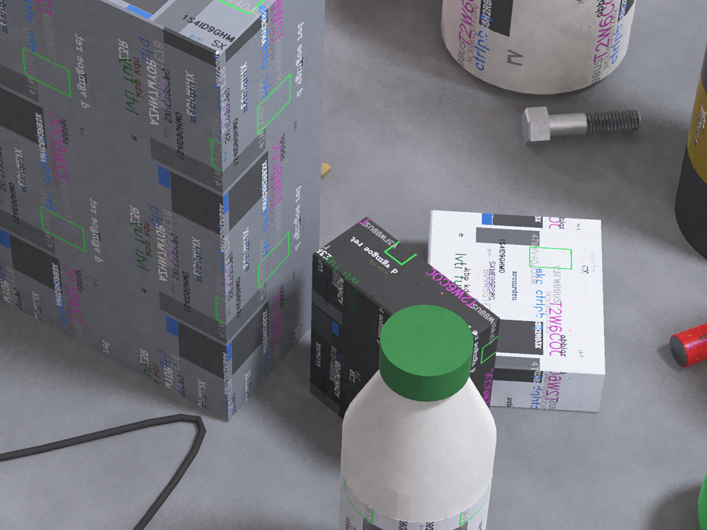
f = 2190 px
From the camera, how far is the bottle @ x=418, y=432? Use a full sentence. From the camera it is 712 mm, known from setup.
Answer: In camera coordinates, the bottle @ x=418, y=432 has a depth of 712 mm.
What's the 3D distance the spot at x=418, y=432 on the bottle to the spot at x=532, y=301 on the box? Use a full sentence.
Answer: The straight-line distance between the spot at x=418, y=432 on the bottle and the spot at x=532, y=301 on the box is 192 mm.
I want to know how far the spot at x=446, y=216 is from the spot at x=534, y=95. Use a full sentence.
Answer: In the real scene, the spot at x=446, y=216 and the spot at x=534, y=95 are separated by 114 mm, point to point.
